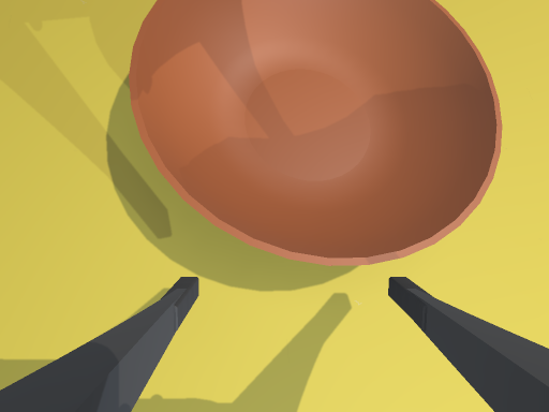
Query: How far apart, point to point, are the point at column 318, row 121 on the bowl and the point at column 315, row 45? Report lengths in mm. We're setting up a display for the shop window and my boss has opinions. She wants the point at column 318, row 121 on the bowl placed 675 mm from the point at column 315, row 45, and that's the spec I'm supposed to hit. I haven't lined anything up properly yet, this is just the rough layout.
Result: 55
